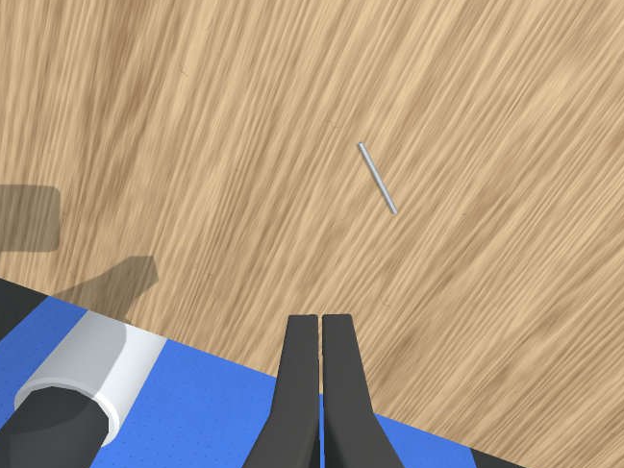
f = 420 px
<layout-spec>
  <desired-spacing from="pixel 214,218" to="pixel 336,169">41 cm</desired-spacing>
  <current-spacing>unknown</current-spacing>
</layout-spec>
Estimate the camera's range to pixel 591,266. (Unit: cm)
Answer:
It's roughly 30.7 cm from the lens.
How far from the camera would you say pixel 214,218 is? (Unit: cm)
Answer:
It's 30.1 cm away.
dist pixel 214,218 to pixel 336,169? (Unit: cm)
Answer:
About 9.4 cm apart.
